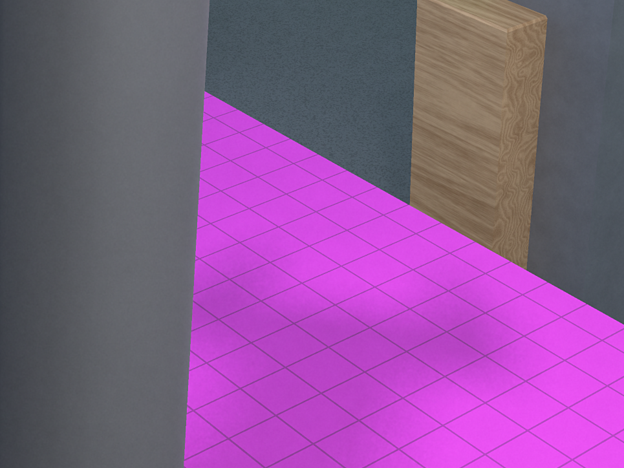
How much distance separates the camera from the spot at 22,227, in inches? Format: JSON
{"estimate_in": 15.6}
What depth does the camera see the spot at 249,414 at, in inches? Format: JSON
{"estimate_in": 35.6}
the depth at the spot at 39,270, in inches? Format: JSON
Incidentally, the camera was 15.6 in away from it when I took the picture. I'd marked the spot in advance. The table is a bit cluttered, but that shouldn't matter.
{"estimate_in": 15.6}
